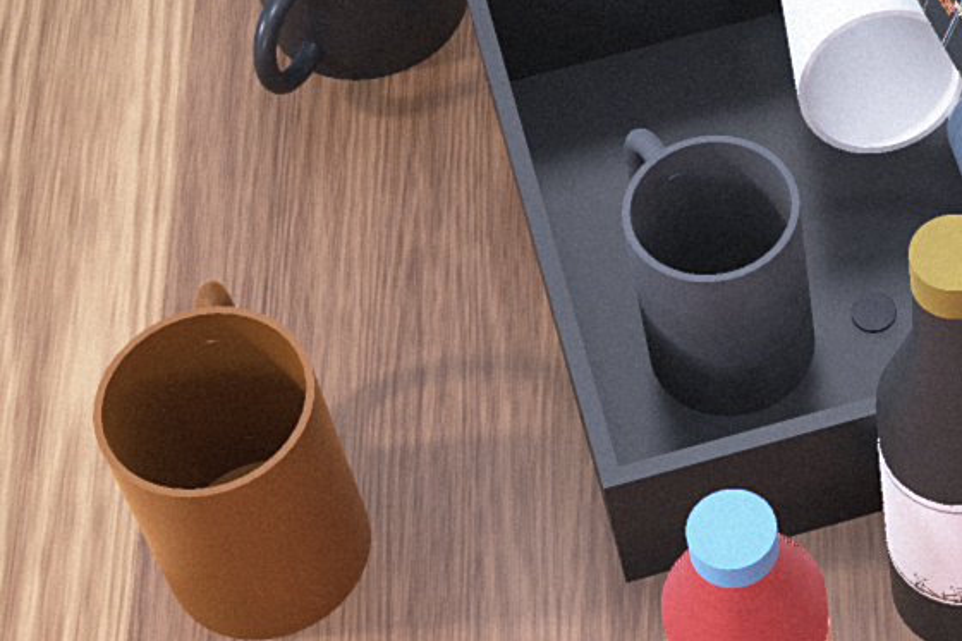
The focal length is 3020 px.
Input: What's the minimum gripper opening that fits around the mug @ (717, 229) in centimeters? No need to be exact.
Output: 7
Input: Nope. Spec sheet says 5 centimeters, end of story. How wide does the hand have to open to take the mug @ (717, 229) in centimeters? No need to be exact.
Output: 5
